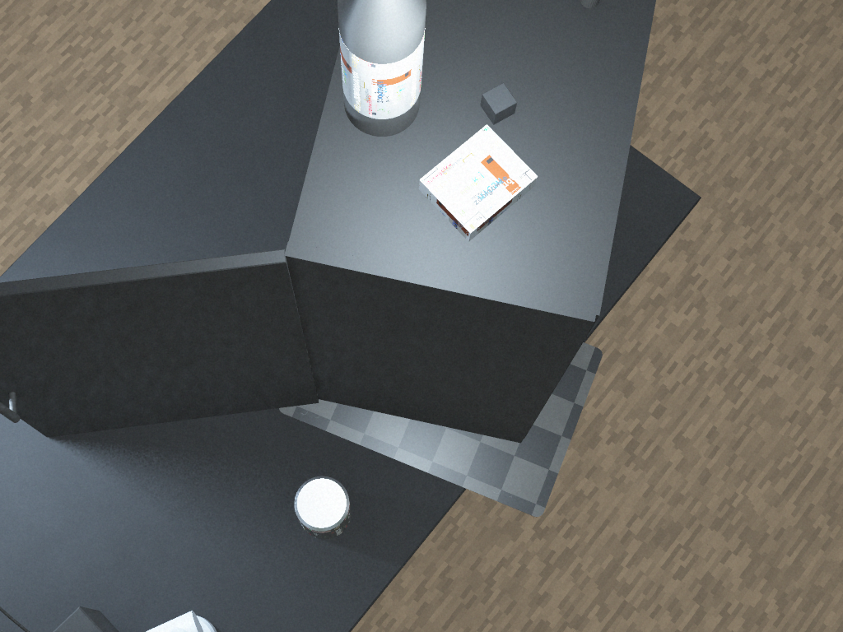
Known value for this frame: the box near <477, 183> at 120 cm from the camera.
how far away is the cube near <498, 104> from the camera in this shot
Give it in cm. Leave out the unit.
122.6
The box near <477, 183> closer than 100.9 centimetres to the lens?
no
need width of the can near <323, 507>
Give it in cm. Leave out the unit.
7.4
